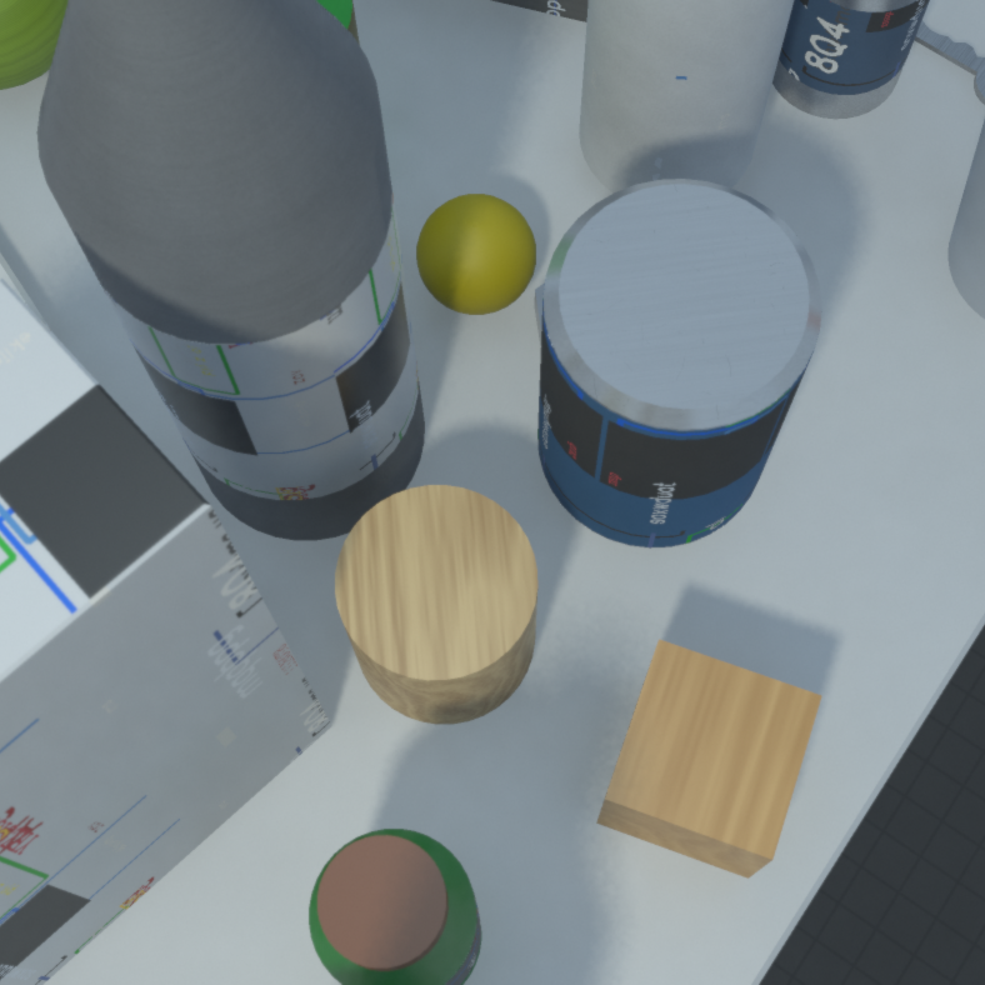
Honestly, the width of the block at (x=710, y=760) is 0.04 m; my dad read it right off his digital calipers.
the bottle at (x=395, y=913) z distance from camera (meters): 0.31
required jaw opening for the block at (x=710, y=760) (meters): 0.04
